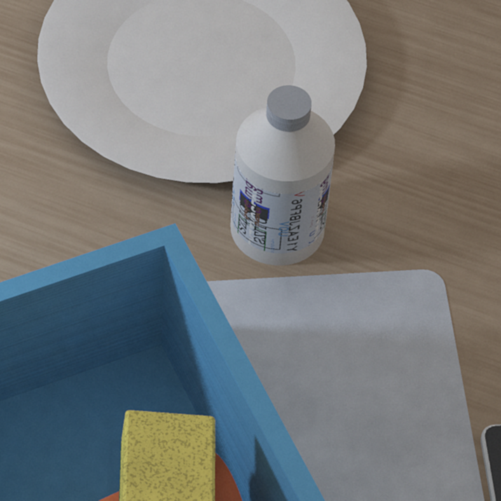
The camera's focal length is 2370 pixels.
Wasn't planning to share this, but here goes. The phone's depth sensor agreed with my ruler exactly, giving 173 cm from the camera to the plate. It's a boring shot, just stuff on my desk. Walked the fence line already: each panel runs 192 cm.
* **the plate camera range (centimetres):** 173
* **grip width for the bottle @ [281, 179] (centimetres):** 6
